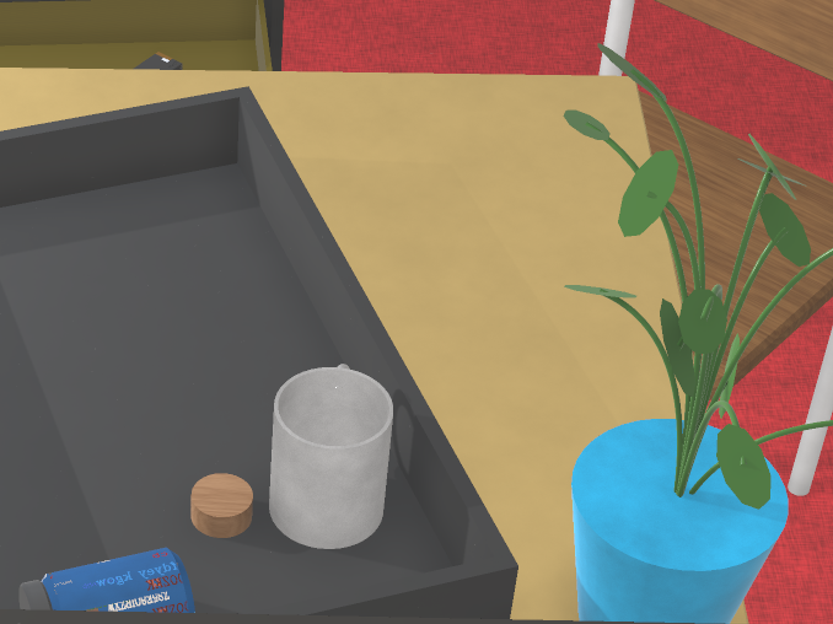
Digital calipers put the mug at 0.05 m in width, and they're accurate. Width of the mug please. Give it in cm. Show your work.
True size = 5.0 cm (your figure)
No estimate is needed, so the answer is 5.0 cm.
